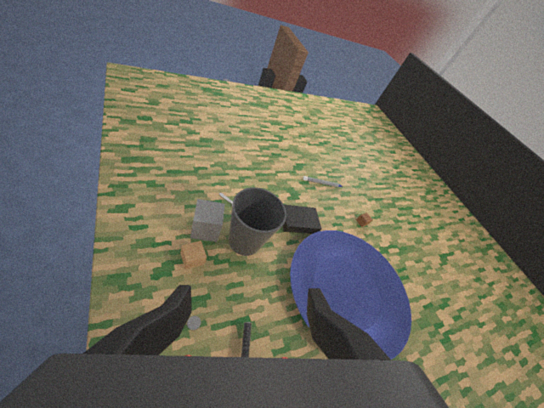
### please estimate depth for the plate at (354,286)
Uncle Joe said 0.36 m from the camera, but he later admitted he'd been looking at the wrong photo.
0.49 m

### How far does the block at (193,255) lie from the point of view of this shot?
0.4 m

